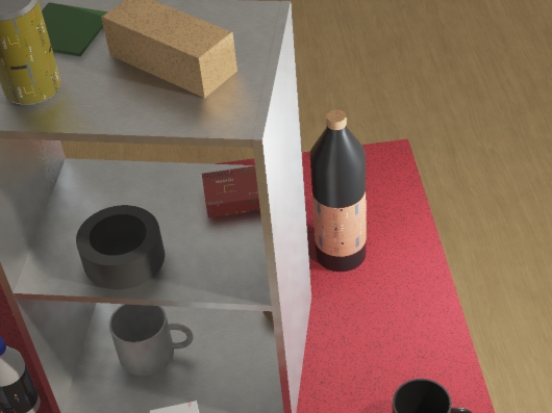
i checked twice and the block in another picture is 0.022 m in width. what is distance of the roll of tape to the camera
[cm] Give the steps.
Real size ≈ 10.6 cm
Edges: (80, 257), (160, 237)
Size in pixels = √((160 - 80)² + (257 - 237)²) = 82 px
Focal length ≈ 1030 px
Depth = focal length × real size / size in pixels = 1030 × 10.6 / 82 = 133.1 cm
